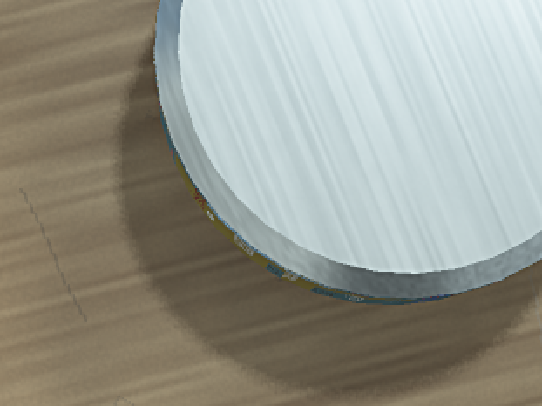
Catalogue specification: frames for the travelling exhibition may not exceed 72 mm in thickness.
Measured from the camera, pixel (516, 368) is 356 mm away.
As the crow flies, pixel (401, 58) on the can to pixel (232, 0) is 30 mm.
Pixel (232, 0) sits 324 mm from the camera.
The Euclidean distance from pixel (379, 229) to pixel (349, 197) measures 7 mm.
